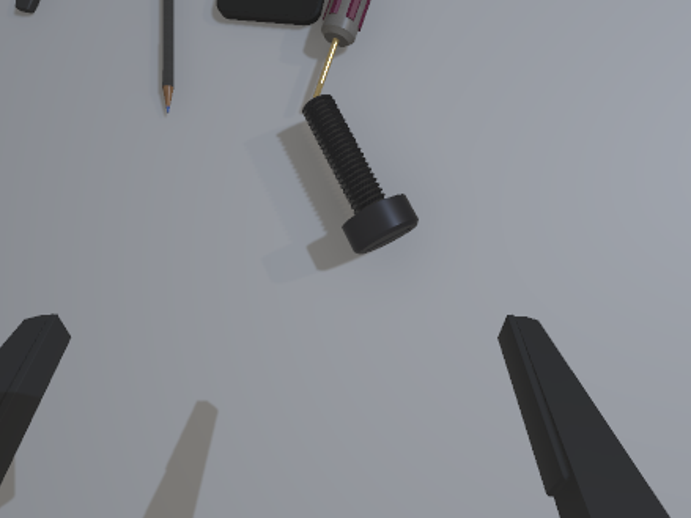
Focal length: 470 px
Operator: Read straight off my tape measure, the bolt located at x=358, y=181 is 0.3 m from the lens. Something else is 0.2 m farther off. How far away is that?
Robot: 0.5 m
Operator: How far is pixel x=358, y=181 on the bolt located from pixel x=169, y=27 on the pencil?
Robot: 0.207 m
